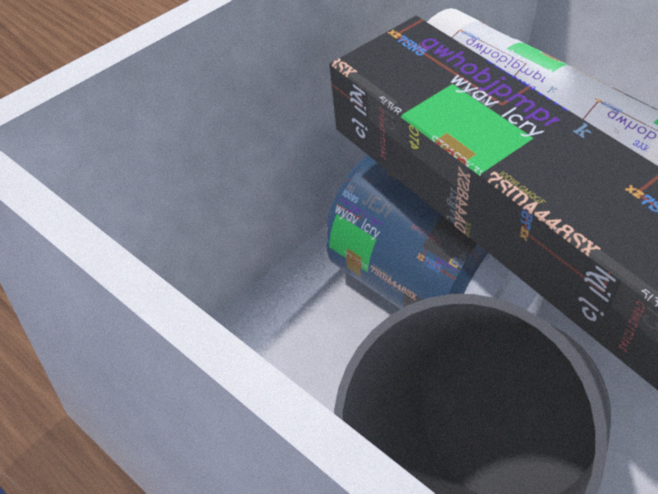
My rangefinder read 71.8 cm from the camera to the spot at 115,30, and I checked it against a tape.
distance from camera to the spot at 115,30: 71.8 cm
